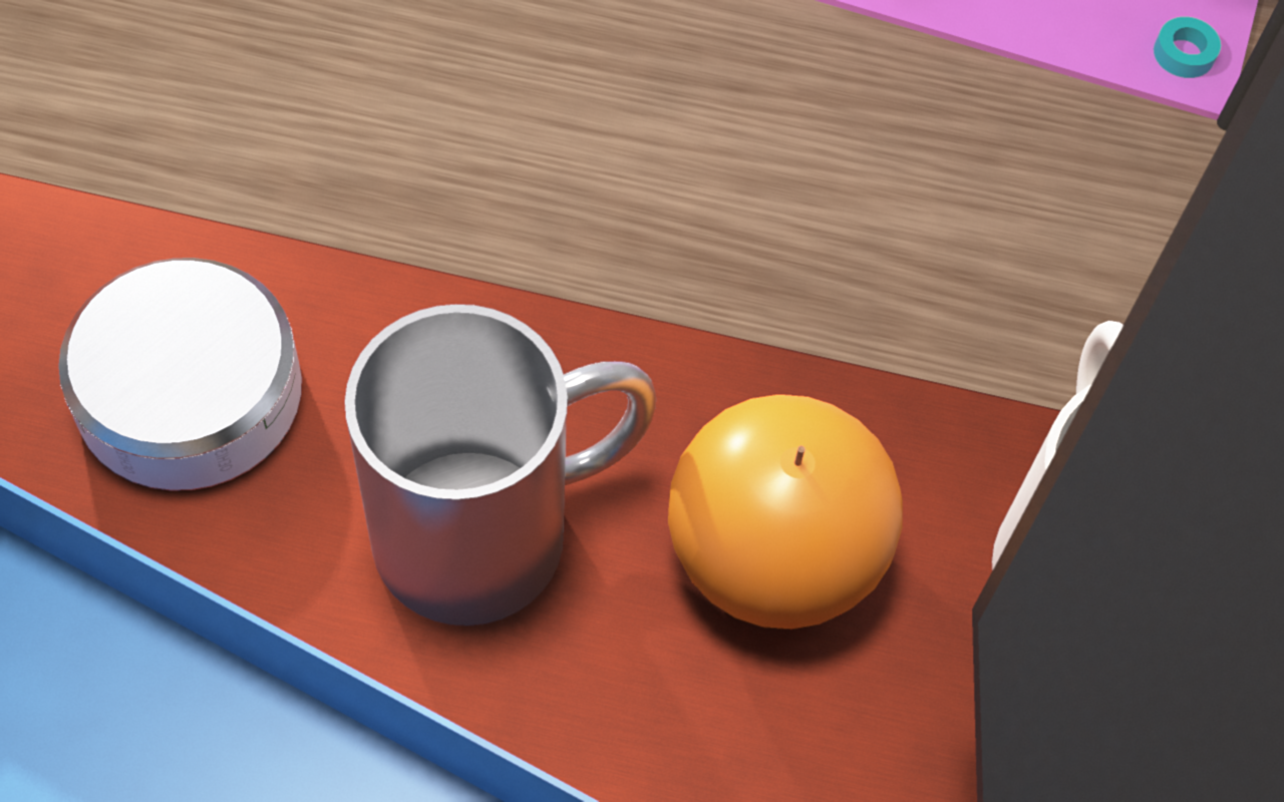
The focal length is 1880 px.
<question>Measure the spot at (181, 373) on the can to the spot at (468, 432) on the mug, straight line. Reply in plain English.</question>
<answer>That's roughly 0.106 metres.</answer>
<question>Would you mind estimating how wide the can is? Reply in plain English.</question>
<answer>0.083 metres</answer>
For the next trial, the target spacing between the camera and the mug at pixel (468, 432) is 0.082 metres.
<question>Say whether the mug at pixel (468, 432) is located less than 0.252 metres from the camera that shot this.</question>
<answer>No.</answer>
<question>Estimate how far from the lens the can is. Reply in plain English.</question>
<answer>The camera is 0.684 metres from the can.</answer>
